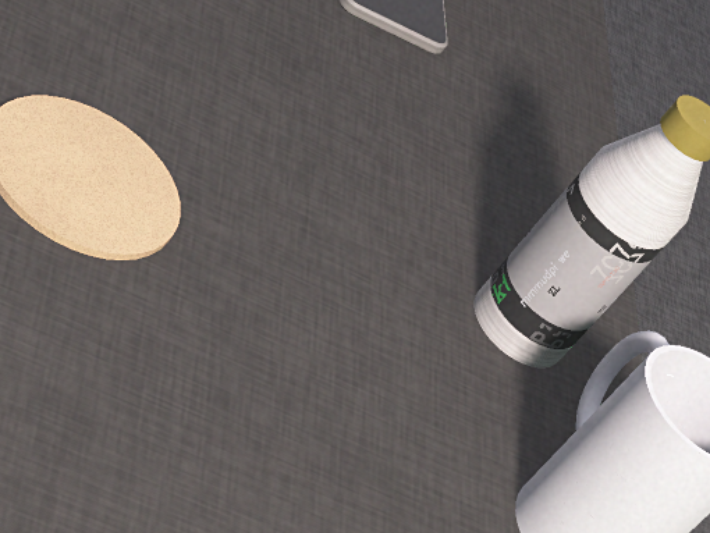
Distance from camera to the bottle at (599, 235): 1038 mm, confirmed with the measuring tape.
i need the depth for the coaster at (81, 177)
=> 993 mm.
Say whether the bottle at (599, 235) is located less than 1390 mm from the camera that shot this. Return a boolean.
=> True
